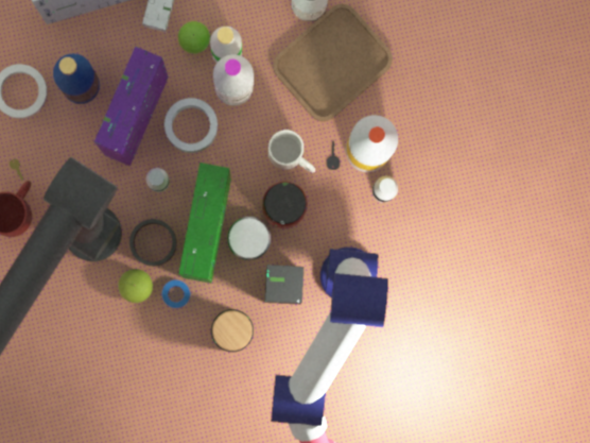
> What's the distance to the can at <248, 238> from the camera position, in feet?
Approximately 13.5 feet.
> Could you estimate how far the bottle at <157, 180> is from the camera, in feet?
13.3 feet or so.
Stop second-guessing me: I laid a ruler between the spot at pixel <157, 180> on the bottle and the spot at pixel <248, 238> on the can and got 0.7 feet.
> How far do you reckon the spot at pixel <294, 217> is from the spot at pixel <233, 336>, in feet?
Straight line: 0.8 feet.
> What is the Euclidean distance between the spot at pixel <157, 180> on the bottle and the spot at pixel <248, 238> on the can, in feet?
Straight line: 0.7 feet.
